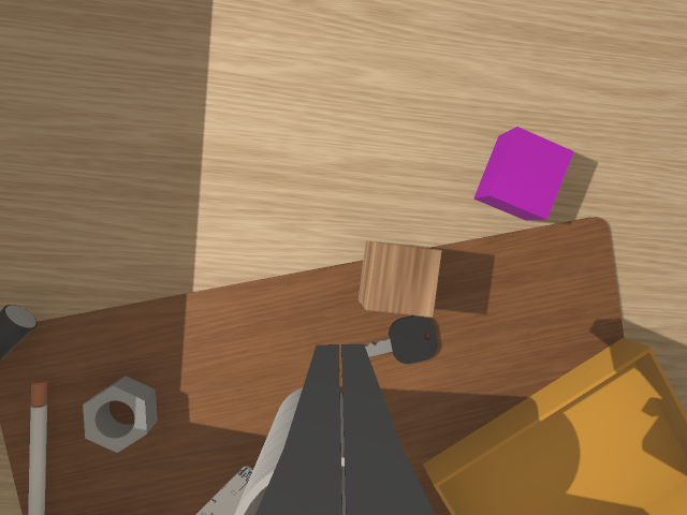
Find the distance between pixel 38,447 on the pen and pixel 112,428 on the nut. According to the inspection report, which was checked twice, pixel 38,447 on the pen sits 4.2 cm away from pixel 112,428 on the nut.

It comes to 4.2 cm.

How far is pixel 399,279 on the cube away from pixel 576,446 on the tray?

It comes to 16.9 cm.

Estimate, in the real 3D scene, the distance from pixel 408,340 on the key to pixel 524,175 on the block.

I get 11.7 cm.

